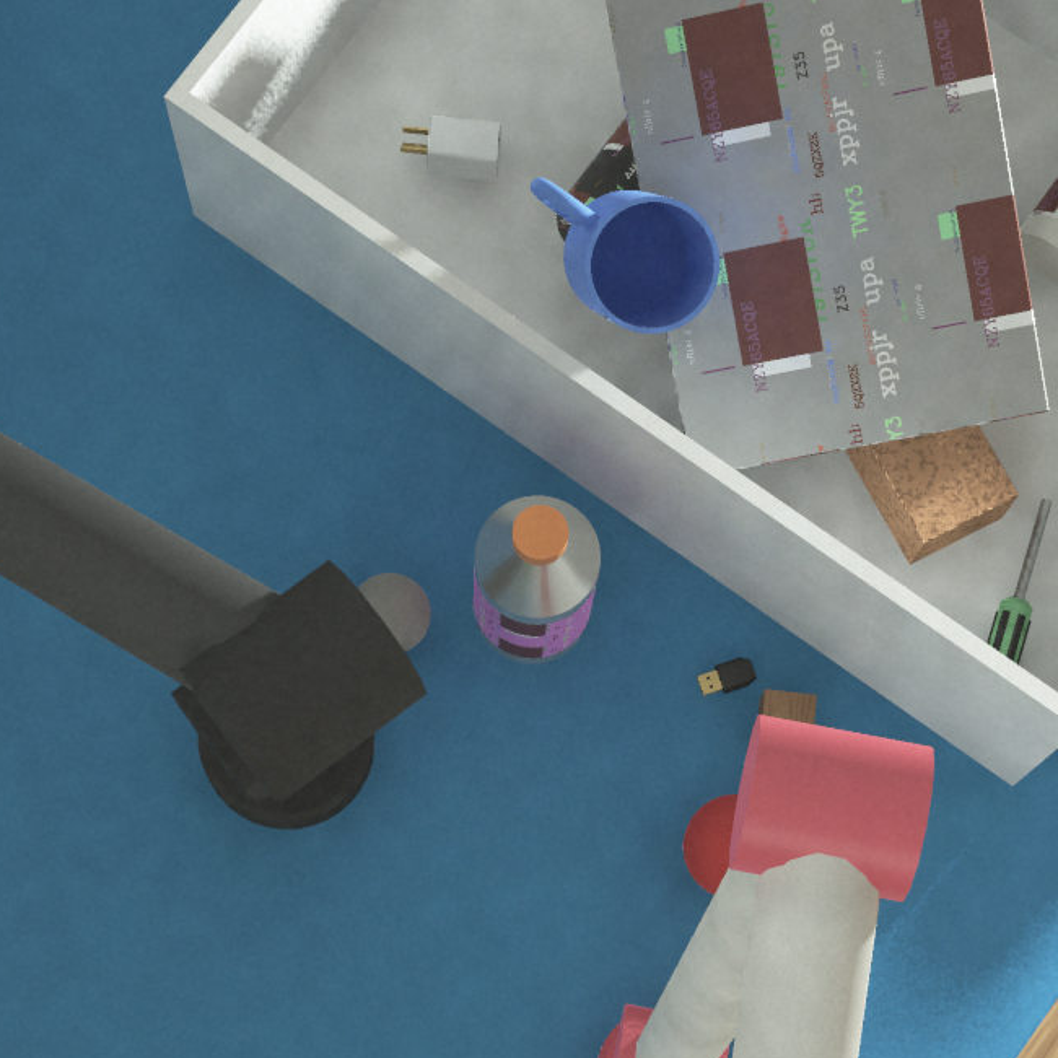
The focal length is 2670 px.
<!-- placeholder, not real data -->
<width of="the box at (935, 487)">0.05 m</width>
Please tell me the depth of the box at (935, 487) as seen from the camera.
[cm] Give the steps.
Physical span: about 7.3 cm
Endpoints: (879, 508), (990, 446)
Apparent span = sqrt((990 - 879)^2 + (508 - 446)^2) = 127 px
Depth = focal length * physical span / apparent span = 2670 * 7.3 / 127 = 153.5 cm
